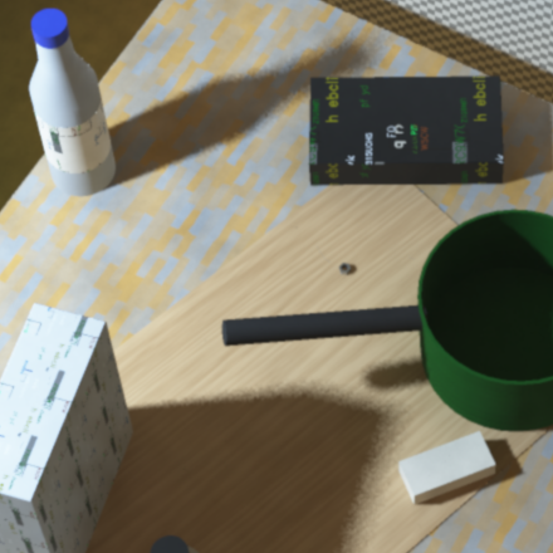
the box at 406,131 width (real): 0.3 ft
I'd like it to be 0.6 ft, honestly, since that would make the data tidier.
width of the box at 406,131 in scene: 0.3 ft
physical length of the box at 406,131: 0.6 ft
